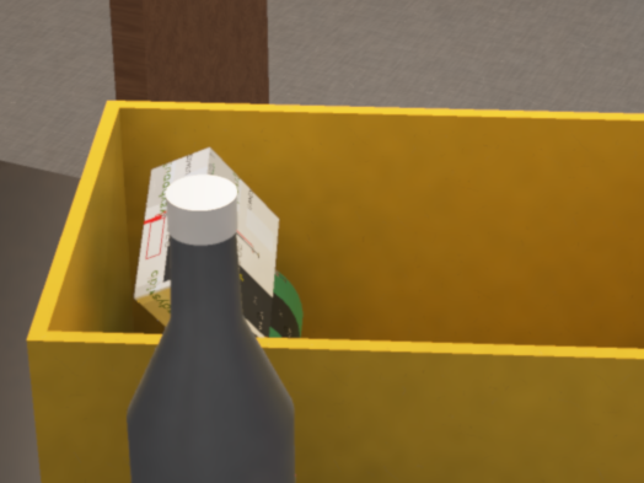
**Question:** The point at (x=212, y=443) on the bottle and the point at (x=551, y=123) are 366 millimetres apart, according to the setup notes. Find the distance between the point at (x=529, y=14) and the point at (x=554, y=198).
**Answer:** 1854 millimetres

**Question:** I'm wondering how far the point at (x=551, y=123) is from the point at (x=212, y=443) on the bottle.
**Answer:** 366 millimetres

